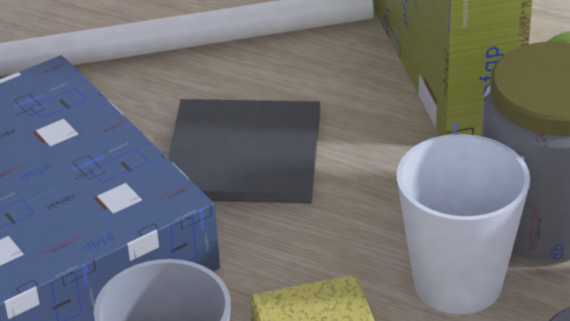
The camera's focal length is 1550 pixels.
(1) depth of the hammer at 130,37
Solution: Roughly 1171 millimeters
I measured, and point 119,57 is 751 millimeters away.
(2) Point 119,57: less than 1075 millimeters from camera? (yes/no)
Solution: Yes
